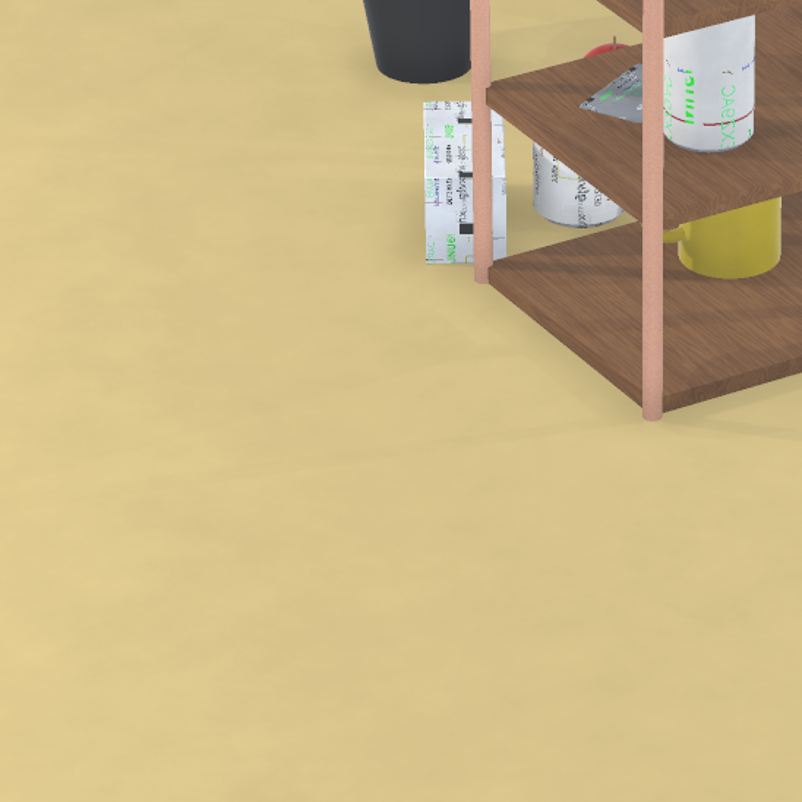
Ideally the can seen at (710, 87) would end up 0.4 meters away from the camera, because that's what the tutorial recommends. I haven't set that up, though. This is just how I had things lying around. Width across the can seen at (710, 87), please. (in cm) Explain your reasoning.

Distance from the camera ≈ 404.3 cm
Edge pixels: (663, 83), (752, 83)
Span in the image = 752 − 663 = 89 px
Focal length ≈ 5580 px
Actual span = distance from the camera × span in the image / focal length = 404.3 × 89 / 5580 = 6.4 cm
